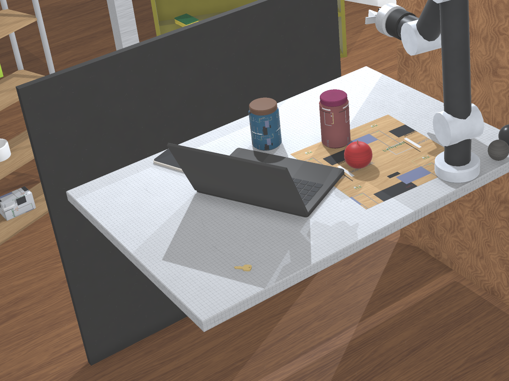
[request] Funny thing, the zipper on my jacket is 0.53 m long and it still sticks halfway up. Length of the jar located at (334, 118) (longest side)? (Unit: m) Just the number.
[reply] 0.15
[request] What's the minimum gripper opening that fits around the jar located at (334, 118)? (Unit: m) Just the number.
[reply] 0.07
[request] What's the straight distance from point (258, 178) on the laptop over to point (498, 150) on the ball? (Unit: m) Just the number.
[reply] 0.59
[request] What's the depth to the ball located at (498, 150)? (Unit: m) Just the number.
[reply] 2.24
